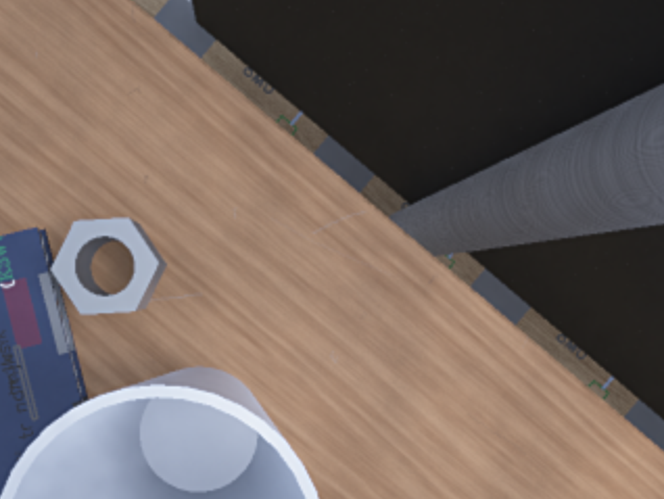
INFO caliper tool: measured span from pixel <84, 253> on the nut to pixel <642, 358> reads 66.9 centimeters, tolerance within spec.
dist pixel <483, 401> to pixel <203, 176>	12.8 centimeters
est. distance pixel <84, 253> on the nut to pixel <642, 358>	66.9 centimeters
